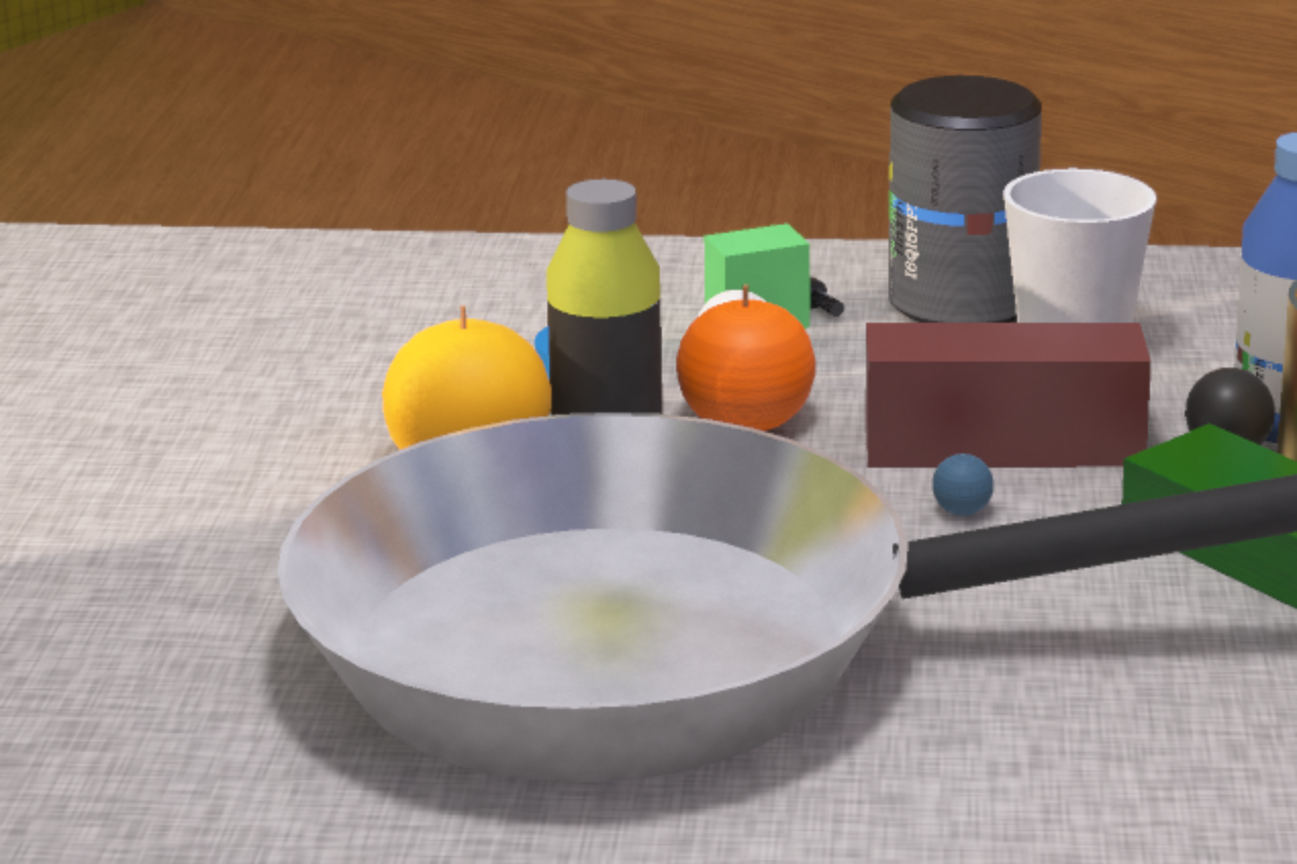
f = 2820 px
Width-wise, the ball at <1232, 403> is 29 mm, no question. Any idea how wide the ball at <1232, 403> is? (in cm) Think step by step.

Physical size ≈ 2.9 cm (from the question)
Answer: 2.9 cm
